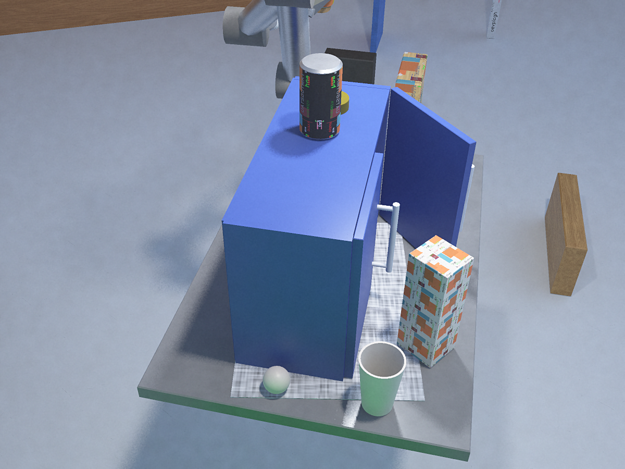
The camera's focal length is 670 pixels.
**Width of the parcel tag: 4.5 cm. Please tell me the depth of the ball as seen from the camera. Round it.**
Roughly 103 cm.

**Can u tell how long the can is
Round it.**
Maybe 13 cm.

